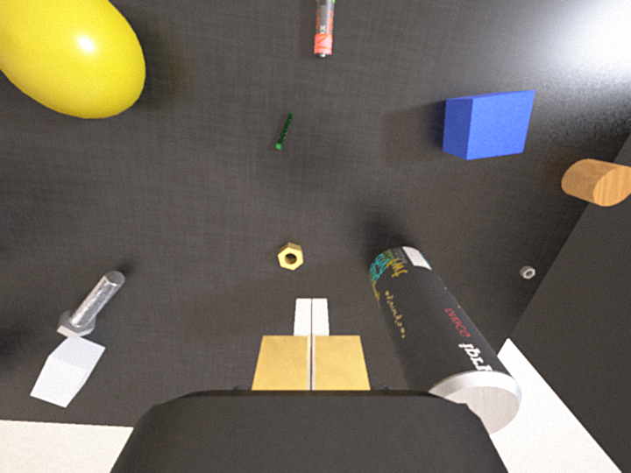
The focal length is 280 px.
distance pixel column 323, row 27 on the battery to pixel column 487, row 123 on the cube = 11.7 centimetres
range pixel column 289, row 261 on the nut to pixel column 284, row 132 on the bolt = 10.8 centimetres
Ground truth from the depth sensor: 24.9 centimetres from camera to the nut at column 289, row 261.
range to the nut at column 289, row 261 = 24.9 centimetres
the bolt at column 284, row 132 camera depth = 20.1 centimetres
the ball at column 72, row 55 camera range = 13.1 centimetres
